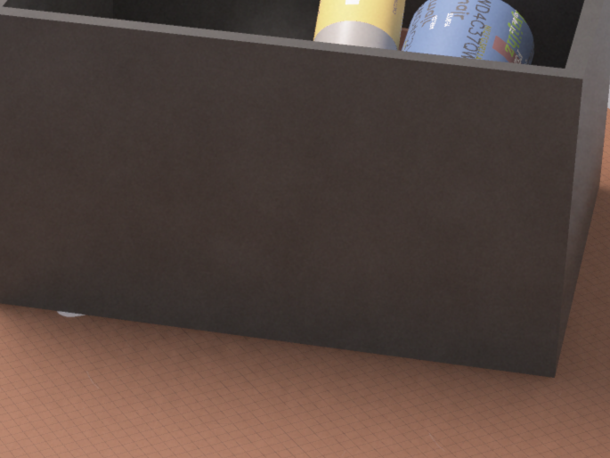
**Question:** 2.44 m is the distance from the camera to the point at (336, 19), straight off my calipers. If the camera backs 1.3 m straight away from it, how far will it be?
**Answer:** That comes to 3.74 m.

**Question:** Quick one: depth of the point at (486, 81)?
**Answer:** Depth: 2.23 m.

